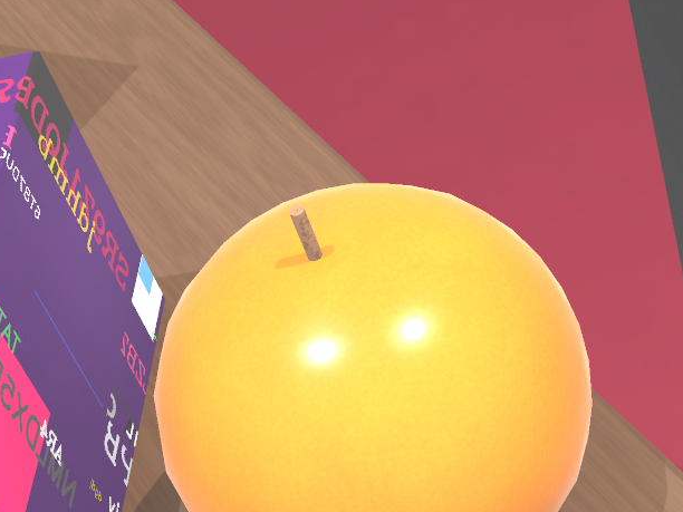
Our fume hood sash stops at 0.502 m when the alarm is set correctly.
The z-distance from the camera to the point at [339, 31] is 1.747 m.
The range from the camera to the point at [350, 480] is 0.254 m.
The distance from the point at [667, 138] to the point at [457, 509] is 0.707 m.
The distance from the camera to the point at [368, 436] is 0.253 m.
